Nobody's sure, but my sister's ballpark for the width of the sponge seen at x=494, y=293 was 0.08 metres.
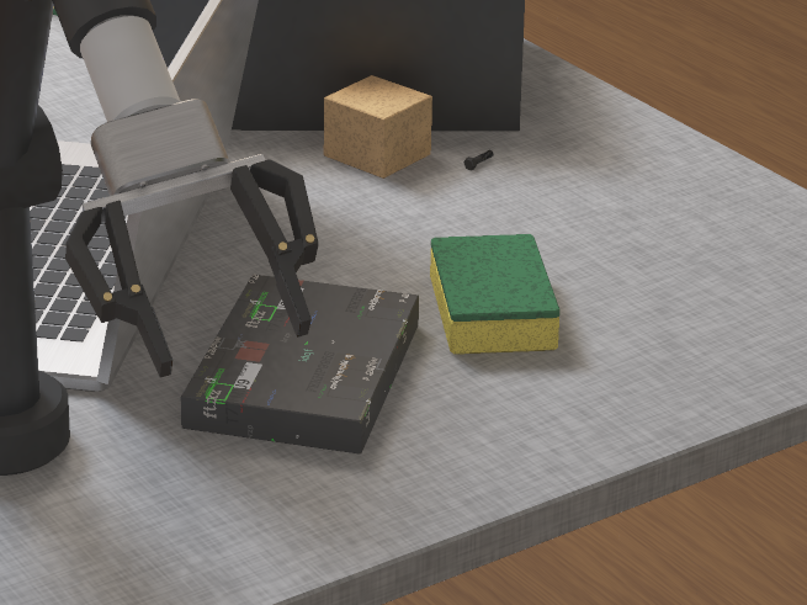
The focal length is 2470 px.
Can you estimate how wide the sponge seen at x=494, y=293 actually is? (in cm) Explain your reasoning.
Depth ≈ 170.2 cm
Endpoints: (434, 296), (553, 291)
Apparent size = √((553 - 434)² + (296 - 291)²) = 119 px
True size = depth · apparent size / focal length = 170.2 · 119 / 2470 = 8.2 cm
